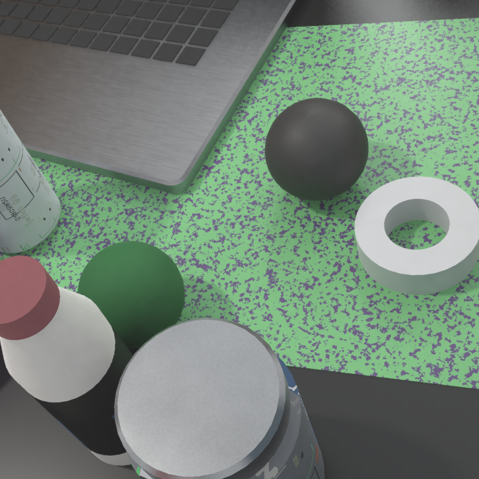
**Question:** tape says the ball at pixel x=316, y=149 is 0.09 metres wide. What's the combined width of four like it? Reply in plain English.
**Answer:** That would be 0.36 metres.

